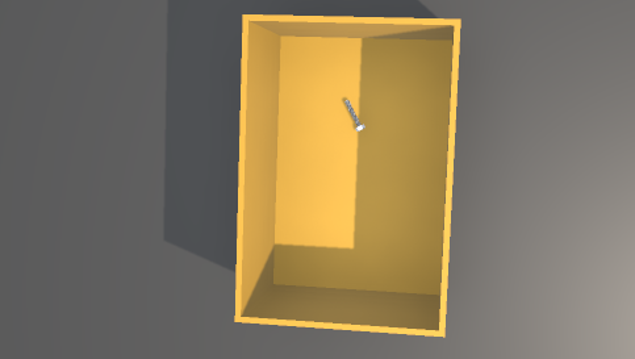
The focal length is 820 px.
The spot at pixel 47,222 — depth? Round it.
49 centimeters.
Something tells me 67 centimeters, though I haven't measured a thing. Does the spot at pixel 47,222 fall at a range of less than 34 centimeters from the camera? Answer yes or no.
No.
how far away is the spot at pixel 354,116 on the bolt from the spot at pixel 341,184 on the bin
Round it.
4 centimeters.
